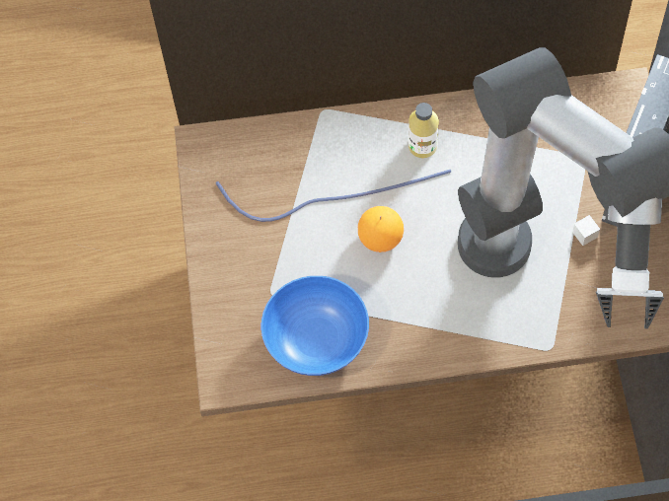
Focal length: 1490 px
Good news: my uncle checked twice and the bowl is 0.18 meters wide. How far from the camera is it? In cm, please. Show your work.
Real size ≈ 18.0 cm, as given
Endpoints: (261, 325), (368, 325)
Size in the image = 368 − 261 = 107 px
Distance = focal length × real size ÷ size in the image = 1490 × 18.0 ÷ 107 = 250.7 cm
